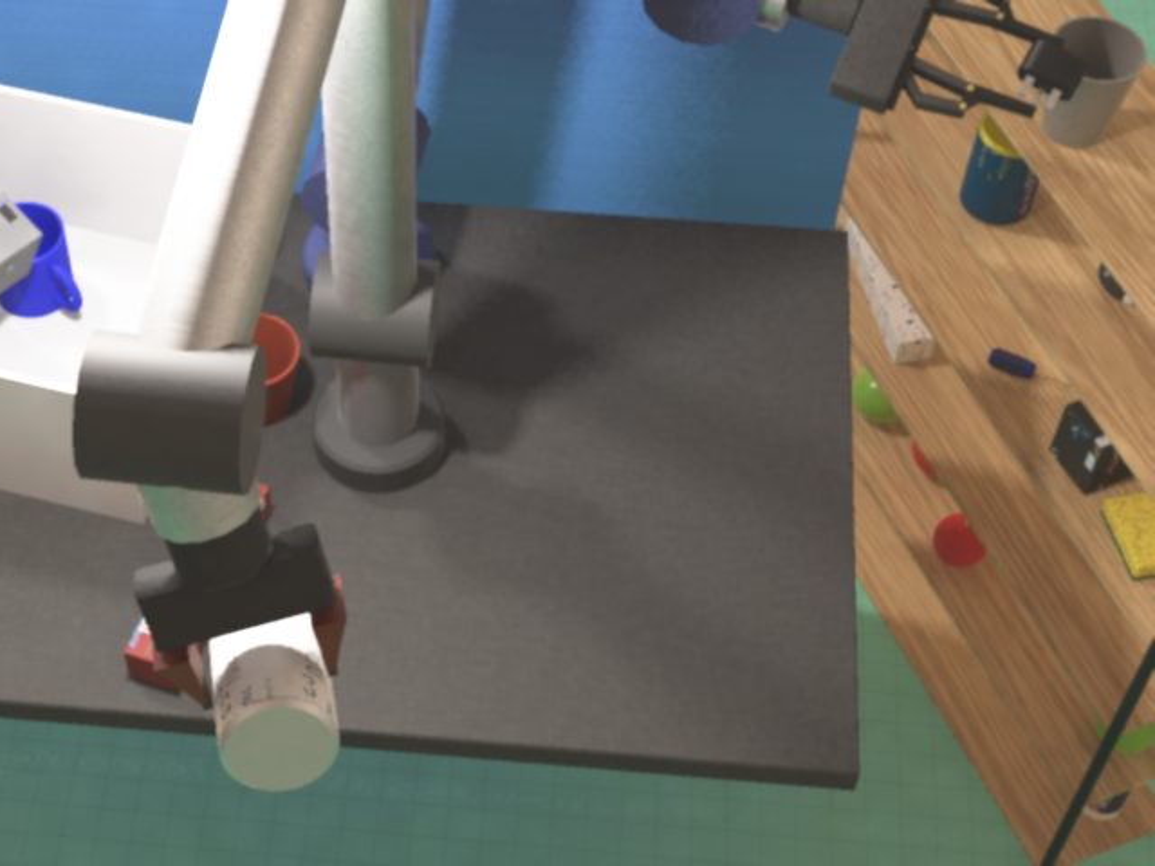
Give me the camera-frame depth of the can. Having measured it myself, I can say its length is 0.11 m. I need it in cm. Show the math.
Physical size = 11.0 cm (from the question)
Edges: (261, 626), (285, 788)
Size in pixels = √((285 − 261)² + (788 − 626)²) = 164 px
Focal length ≈ 2290 px
Distance from the camera = focal length × physical size ÷ size in pixels = 2290 × 11.0 ÷ 164 = 153.6 cm
